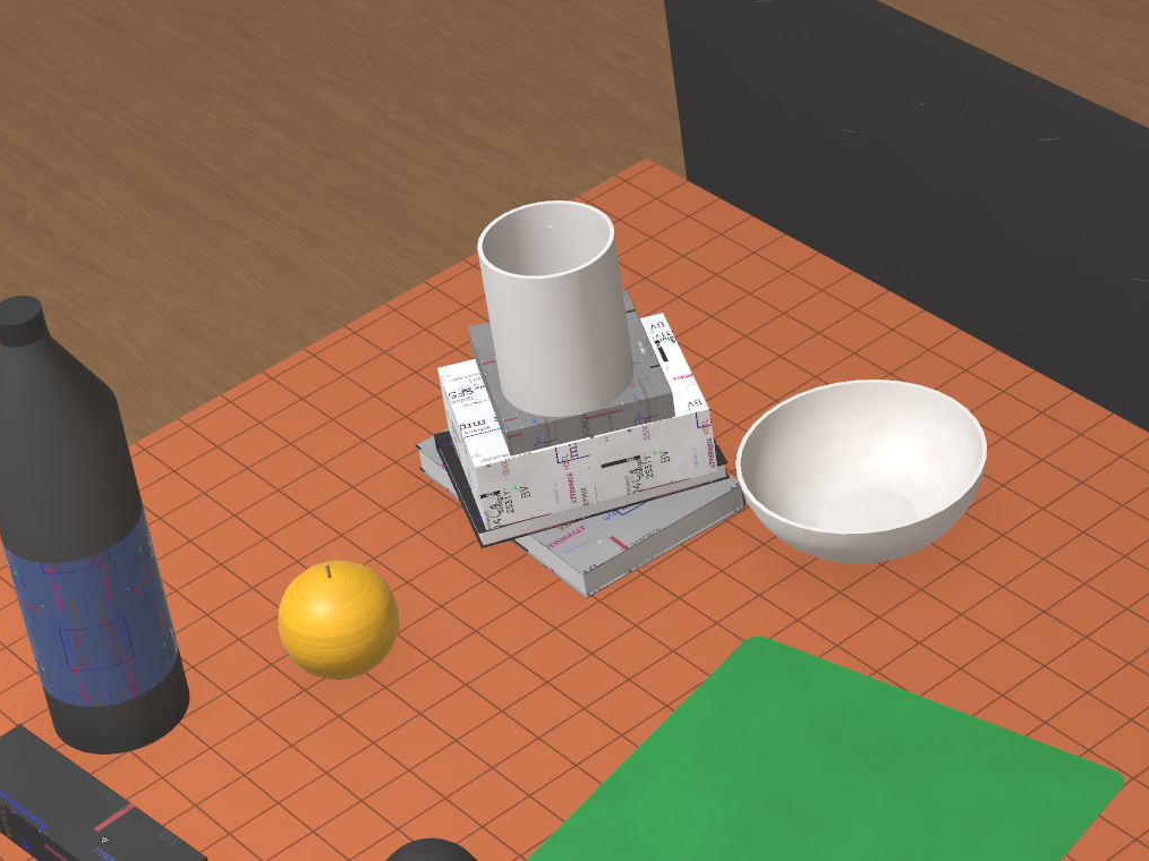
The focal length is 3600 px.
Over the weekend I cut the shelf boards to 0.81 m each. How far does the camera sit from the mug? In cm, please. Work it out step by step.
Real size ~ 13.9 cm
Edge pixels: (540, 202), (570, 415)
Size in the image = sqrt((570 - 540)**2 + (415 - 202)**2) = 215 px
Depth = focal length * real size / size in the image = 3600 * 13.9 / 215 = 232.7 cm
